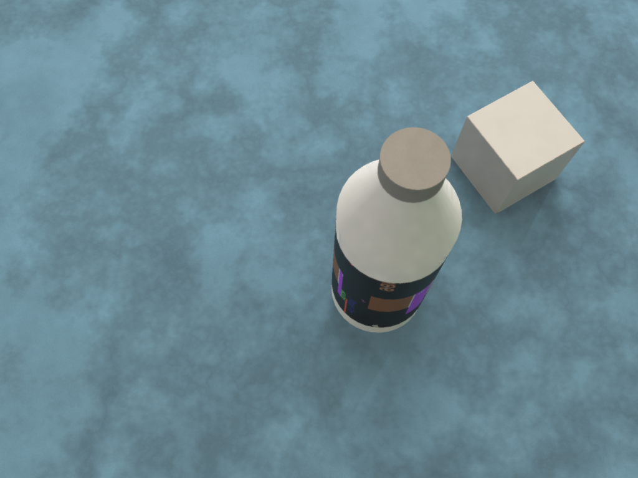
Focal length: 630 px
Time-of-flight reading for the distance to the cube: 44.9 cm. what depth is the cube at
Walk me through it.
Distance: about 44.9 cm (given)
So the depth is 44.9 cm.
